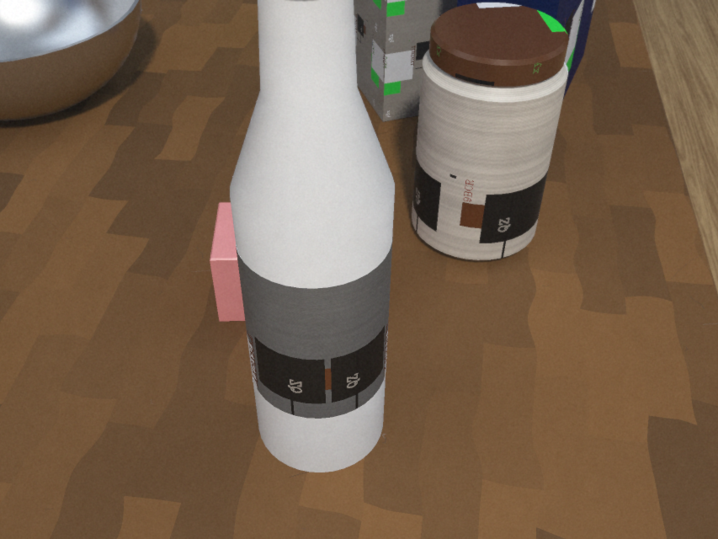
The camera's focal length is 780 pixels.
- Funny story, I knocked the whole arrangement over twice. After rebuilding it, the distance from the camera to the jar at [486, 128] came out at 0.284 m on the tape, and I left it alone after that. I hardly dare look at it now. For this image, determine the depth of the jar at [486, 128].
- 0.284 m.
